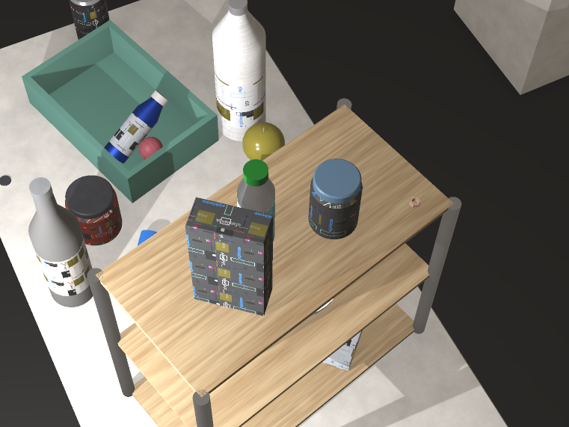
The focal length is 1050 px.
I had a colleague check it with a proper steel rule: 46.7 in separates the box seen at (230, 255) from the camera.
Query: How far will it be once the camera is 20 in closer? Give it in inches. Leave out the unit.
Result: 26.7
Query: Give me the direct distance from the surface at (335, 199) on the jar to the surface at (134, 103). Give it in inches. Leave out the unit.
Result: 30.3
